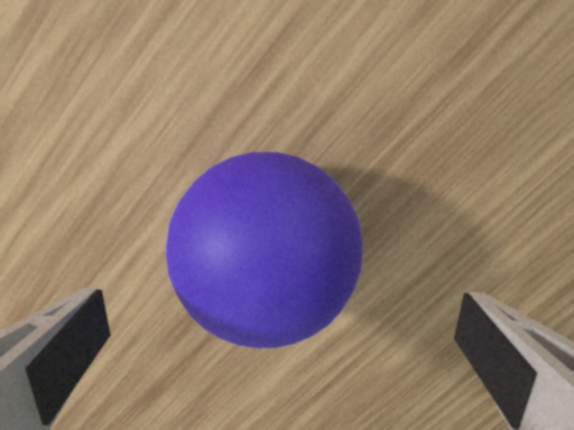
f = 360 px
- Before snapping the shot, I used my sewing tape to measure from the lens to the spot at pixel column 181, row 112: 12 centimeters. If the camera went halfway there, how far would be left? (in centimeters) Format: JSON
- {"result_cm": 6}
